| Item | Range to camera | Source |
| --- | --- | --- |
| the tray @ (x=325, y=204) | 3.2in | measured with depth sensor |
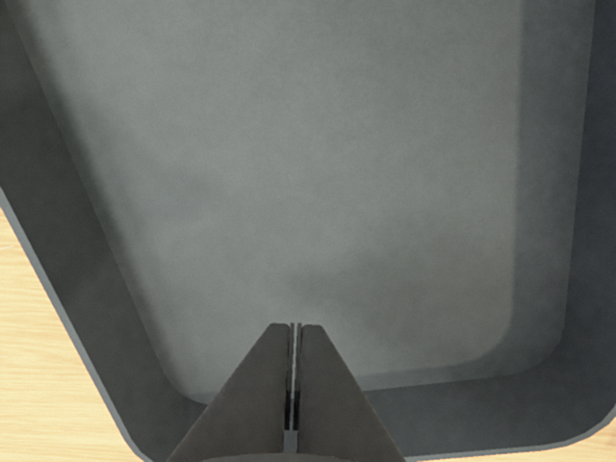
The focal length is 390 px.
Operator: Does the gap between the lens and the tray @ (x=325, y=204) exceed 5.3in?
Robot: no
